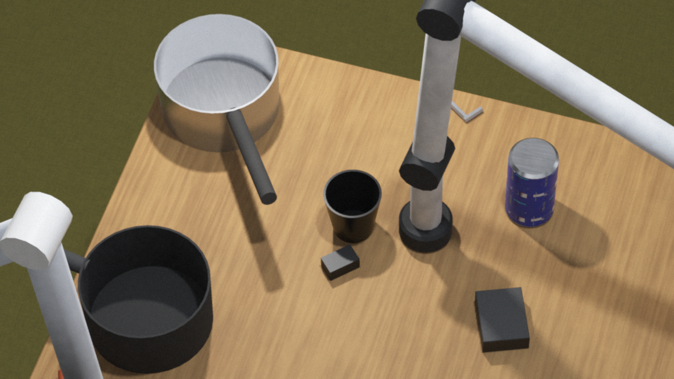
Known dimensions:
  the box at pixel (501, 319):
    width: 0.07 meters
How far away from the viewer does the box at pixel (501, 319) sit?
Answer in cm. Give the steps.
Real size = 7.0 cm (from the question)
Edge pixels: (478, 323), (526, 315)
Apparent size = sqrt((526 - 478)^2 + (323 - 315)^2) = 49 px
Focal length ≈ 2280 px
Distance from the camera = focal length * real size / apparent size = 2280 * 7.0 / 49 = 325.7 cm
